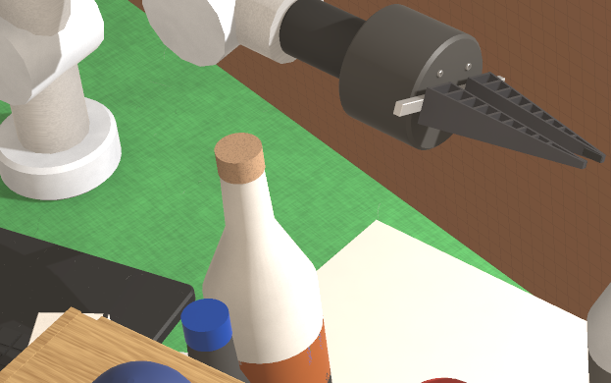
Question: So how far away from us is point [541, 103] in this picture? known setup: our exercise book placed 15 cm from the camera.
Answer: 233 cm

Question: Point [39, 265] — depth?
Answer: 184 cm

